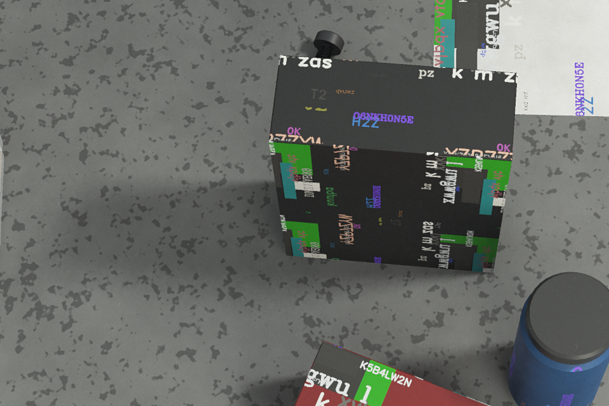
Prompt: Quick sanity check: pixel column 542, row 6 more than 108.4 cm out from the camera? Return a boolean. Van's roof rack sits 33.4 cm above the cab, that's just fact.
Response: true

